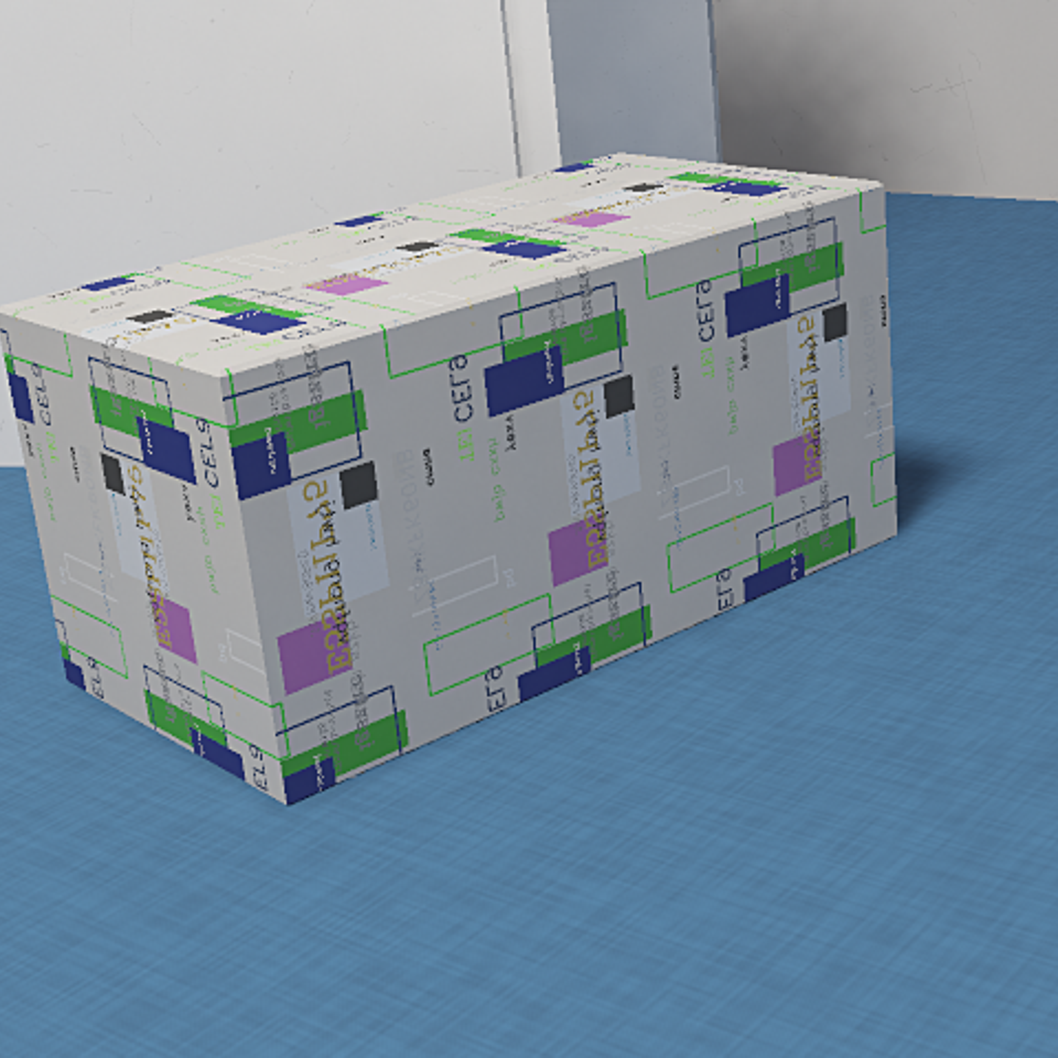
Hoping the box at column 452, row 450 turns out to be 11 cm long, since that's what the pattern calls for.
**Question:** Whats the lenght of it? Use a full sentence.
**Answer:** Along its longest axis, the box at column 452, row 450 measures 14.9 cm.

